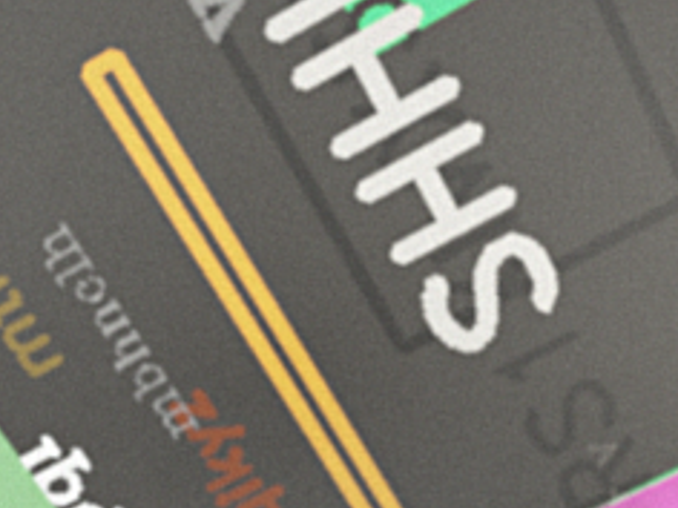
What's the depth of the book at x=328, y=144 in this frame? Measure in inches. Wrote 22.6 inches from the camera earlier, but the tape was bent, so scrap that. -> 3.9 inches
